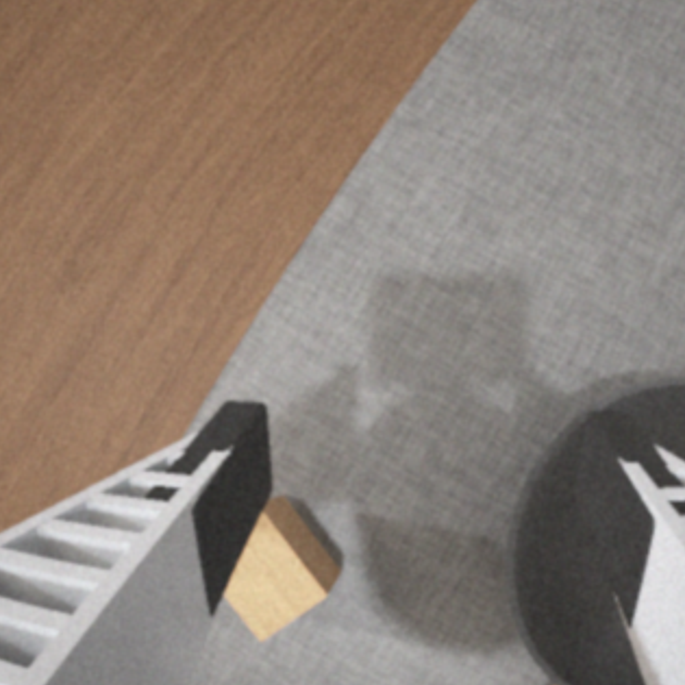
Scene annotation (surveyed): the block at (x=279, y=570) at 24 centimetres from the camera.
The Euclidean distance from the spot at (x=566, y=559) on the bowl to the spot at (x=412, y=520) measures 7.7 centimetres.
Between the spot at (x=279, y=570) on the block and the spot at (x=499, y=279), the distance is 17.6 centimetres.
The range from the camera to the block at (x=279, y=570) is 24 centimetres.
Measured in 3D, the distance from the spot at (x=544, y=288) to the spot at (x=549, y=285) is 0.3 centimetres.
